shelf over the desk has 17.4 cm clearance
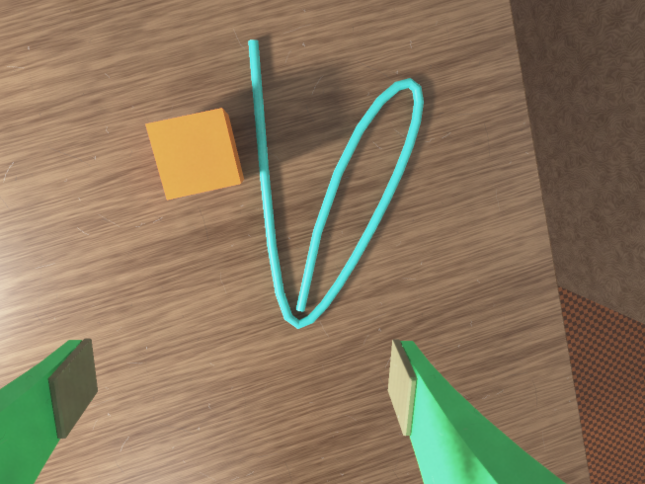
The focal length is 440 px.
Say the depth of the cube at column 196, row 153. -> 25.8 cm
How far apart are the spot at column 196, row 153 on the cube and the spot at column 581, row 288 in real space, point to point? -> 88.6 cm
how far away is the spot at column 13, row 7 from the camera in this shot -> 26.9 cm
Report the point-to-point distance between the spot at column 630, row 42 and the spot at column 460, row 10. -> 47.1 cm
